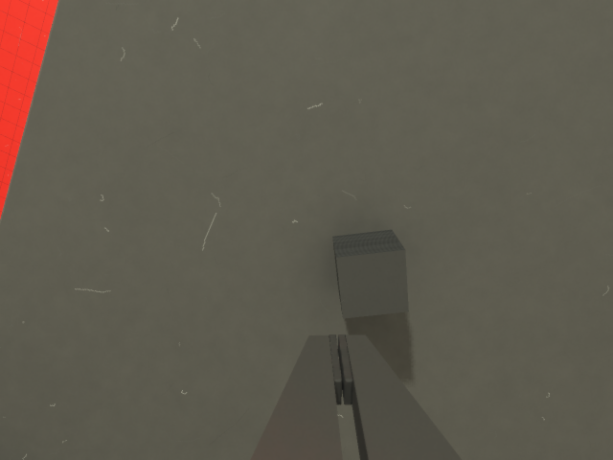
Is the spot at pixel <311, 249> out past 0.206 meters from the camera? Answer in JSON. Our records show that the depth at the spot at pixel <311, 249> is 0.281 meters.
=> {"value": true}
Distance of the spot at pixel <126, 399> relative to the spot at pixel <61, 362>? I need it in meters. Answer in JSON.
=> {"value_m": 0.056}
